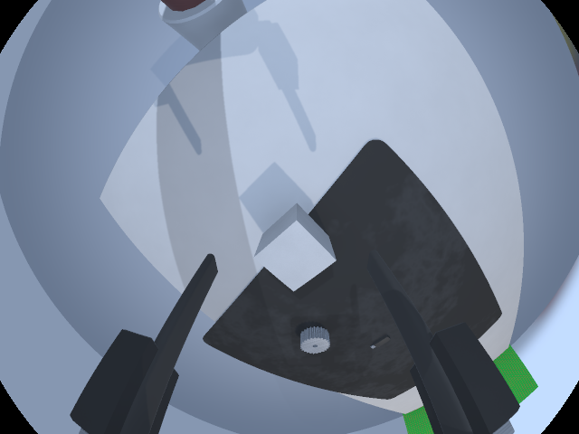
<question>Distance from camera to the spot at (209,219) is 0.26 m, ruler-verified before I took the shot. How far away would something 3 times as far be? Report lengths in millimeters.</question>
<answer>780 millimeters</answer>
